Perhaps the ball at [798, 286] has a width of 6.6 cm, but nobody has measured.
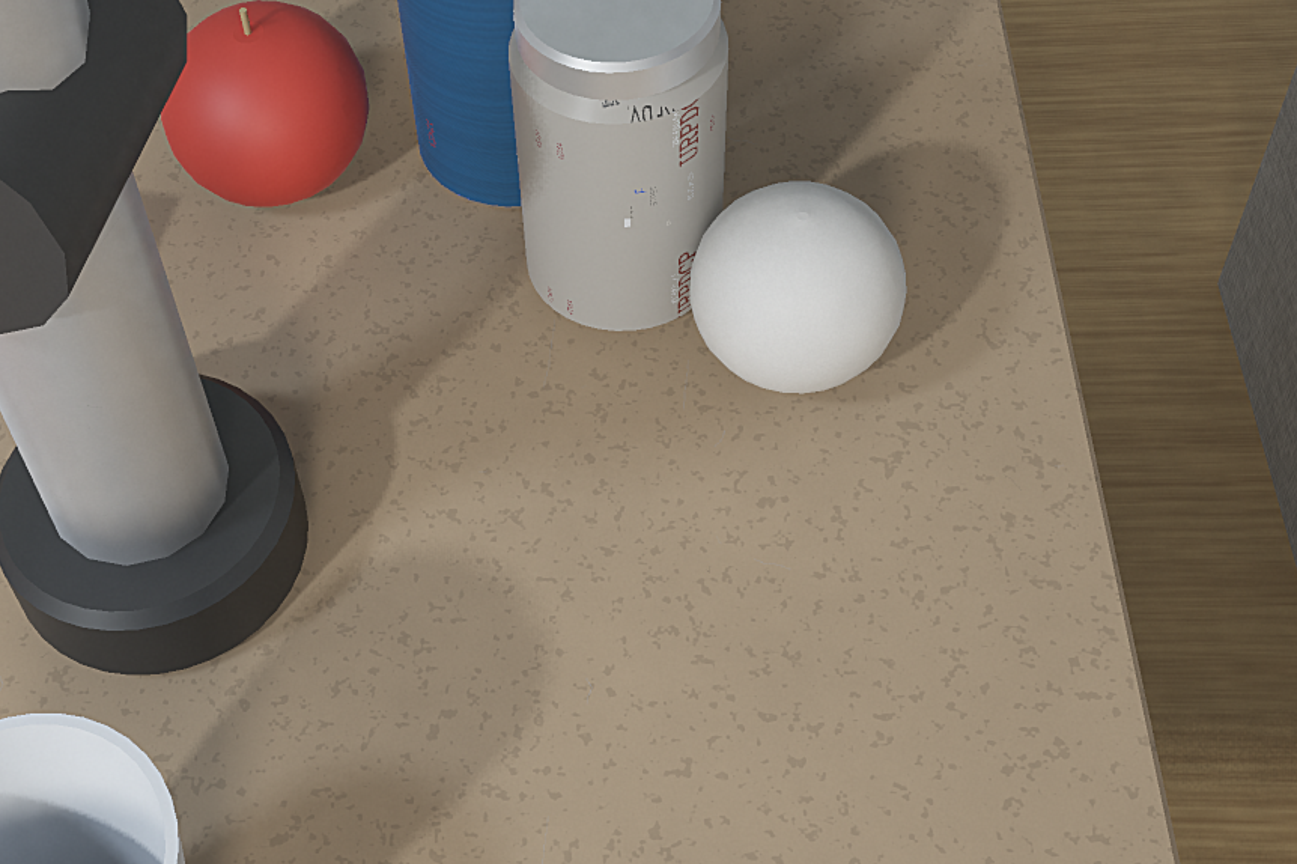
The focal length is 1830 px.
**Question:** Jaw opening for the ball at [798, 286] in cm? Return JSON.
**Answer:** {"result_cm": 6.4}

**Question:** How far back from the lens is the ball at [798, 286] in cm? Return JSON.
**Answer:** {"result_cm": 54.6}

